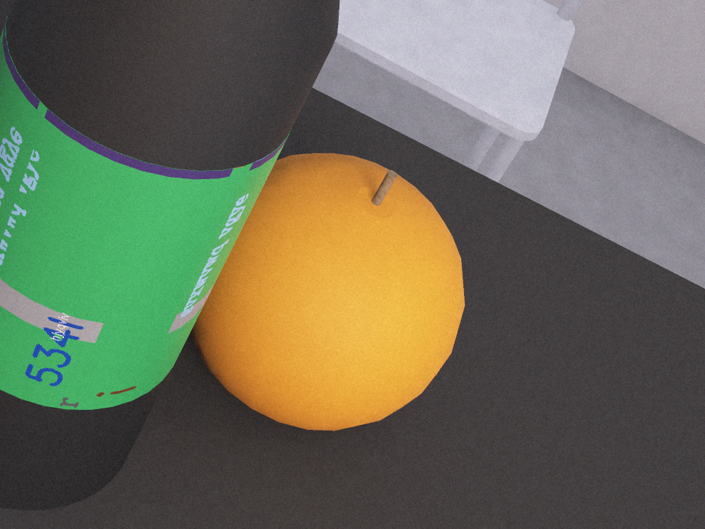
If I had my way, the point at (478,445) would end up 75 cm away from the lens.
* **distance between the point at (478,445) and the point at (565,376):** 5 cm
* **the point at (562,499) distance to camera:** 42.3 cm
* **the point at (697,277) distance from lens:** 311.4 cm
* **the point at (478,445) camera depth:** 42.4 cm
